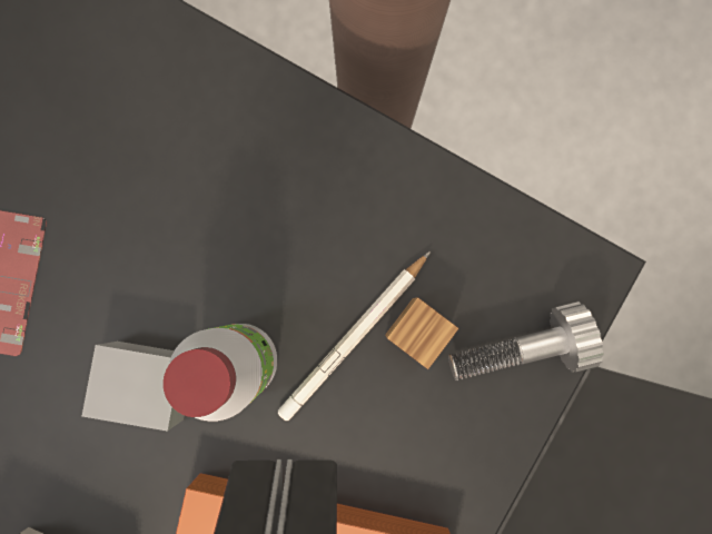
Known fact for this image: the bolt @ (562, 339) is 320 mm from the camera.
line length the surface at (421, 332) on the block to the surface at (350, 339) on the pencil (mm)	45
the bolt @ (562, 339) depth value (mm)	320
